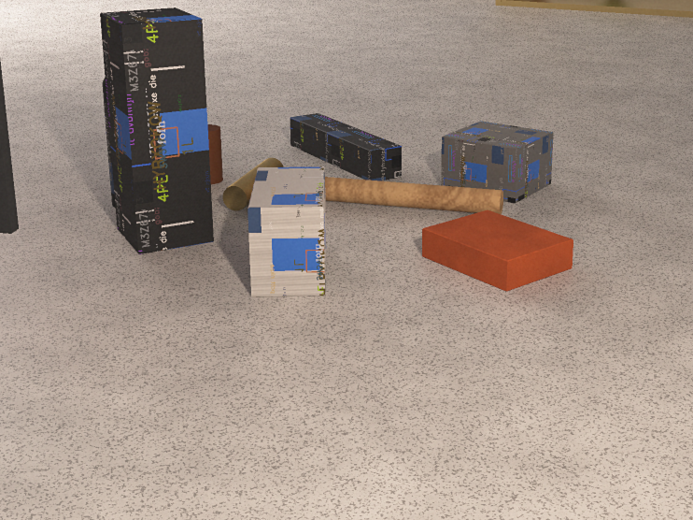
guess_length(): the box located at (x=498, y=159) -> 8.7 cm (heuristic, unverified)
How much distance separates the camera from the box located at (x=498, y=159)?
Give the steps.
True size ≈ 12.1 cm
Edges: (442, 153), (551, 170)
Apparent size = √((551 - 442)² + (170 - 153)²) = 110 px
Focal length ≈ 1090 px
Distance = focal length × true size / apparent size = 1090 × 12.1 / 110 = 119.9 cm
